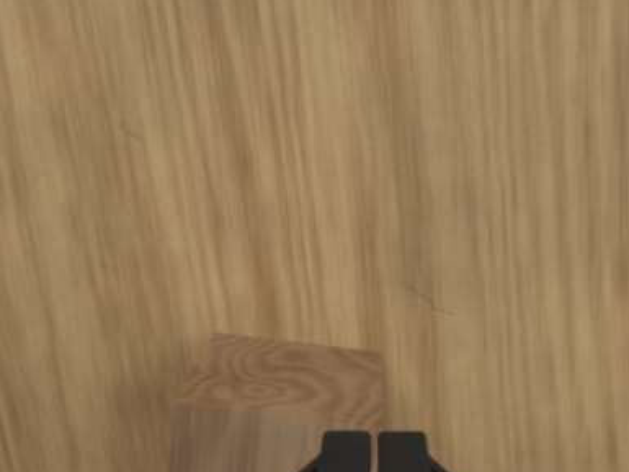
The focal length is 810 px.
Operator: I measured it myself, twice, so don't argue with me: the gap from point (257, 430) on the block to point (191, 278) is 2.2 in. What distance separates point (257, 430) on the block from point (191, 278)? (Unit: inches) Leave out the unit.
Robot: 2.2
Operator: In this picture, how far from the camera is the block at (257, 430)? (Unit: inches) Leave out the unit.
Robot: 6.9
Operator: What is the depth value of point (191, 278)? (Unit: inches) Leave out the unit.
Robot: 8.6
